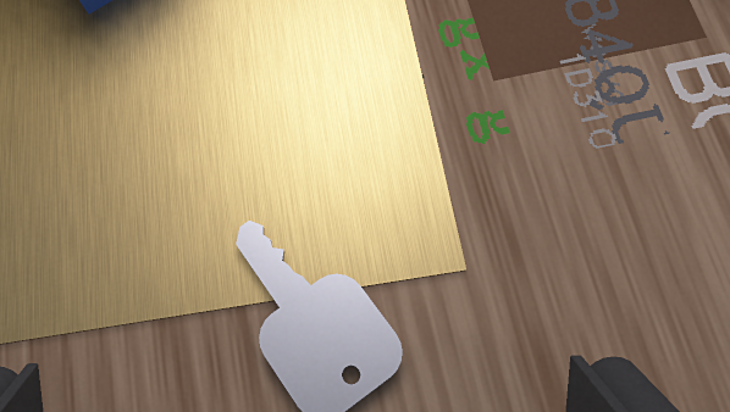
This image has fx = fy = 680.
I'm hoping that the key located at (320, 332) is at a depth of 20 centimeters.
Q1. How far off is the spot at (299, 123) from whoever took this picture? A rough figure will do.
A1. About 17 centimeters.

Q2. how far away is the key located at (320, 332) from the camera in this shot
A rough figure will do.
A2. About 15 centimeters.

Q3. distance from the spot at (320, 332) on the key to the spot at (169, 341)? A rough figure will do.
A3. About 4 centimeters.

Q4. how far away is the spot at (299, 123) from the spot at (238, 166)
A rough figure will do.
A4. About 2 centimeters.

